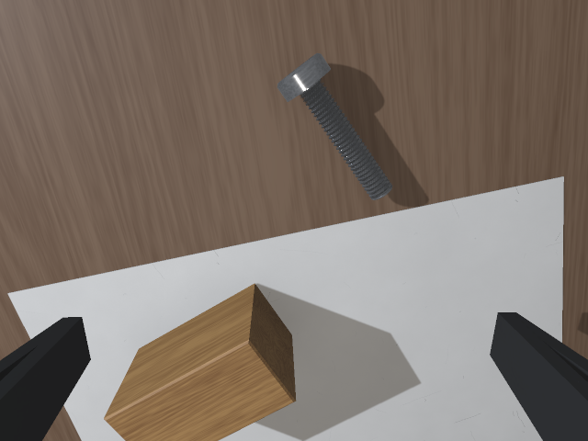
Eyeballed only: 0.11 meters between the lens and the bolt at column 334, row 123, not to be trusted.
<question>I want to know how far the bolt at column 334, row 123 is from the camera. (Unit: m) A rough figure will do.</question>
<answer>0.24 meters</answer>
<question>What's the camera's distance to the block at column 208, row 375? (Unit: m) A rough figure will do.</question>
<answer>0.23 meters</answer>
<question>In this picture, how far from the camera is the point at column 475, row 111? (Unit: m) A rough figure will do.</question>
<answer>0.26 meters</answer>
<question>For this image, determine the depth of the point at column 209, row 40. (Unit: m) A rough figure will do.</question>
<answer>0.24 meters</answer>
